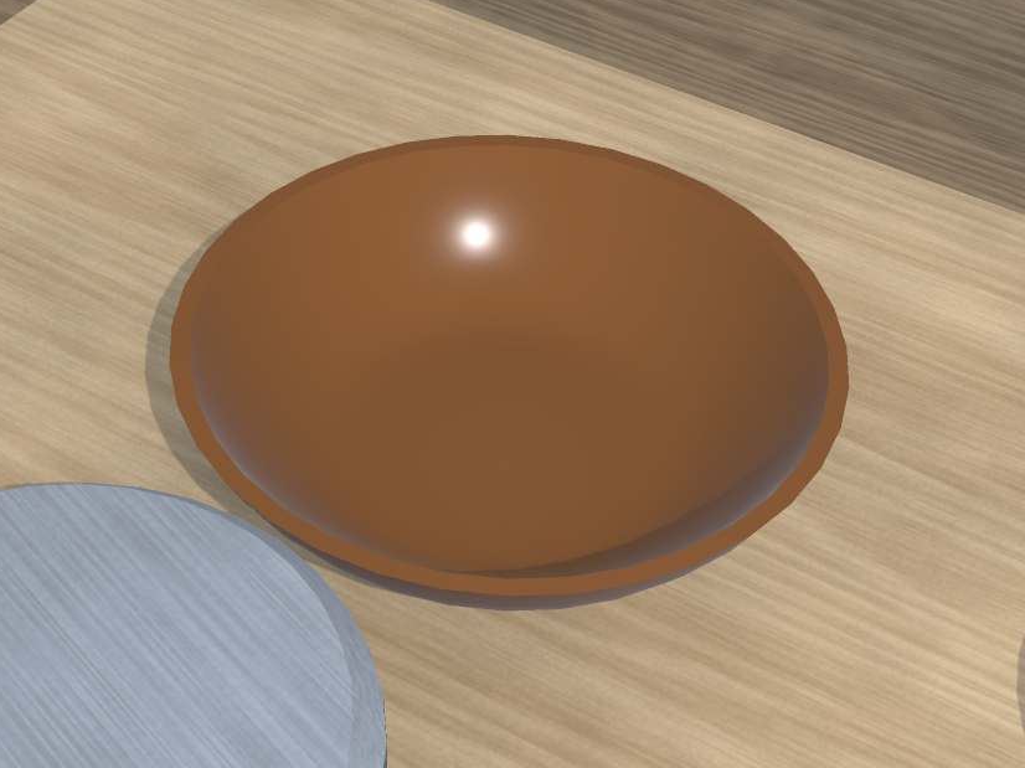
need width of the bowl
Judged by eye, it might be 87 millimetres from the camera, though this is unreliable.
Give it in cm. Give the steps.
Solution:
Depth ≈ 29.4 cm
Edges: (171, 373), (848, 373)
Apparent size = 848 − 171 = 677 px
Focal length ≈ 1960 px
Physical size = depth × apparent size ÷ focal length = 29.4 × 677 ÷ 1960 = 10.2 cm
